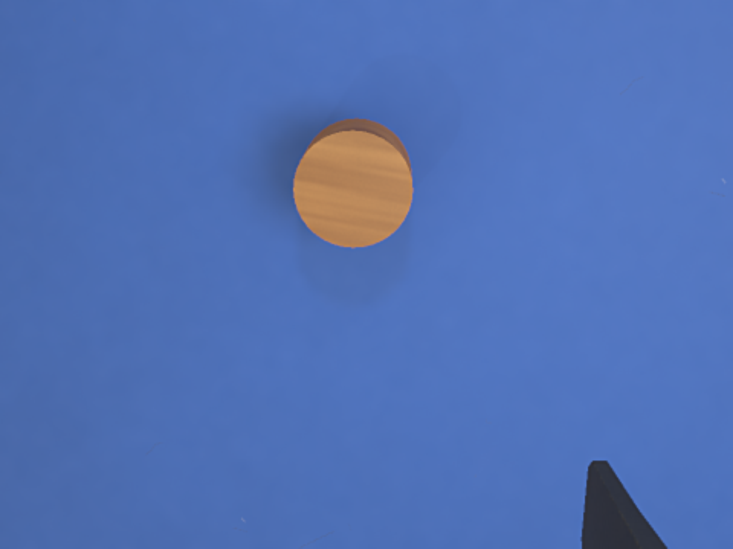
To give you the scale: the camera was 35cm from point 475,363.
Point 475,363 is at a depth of 35cm.
